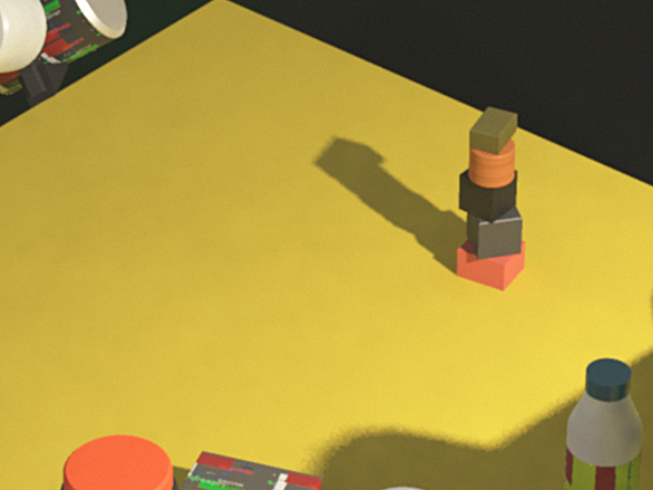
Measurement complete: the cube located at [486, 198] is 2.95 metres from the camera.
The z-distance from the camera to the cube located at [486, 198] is 2.95 metres.
